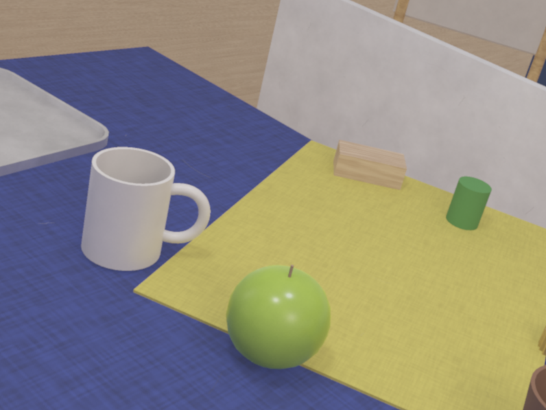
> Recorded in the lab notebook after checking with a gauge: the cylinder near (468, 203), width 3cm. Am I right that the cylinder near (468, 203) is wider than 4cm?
Nope.
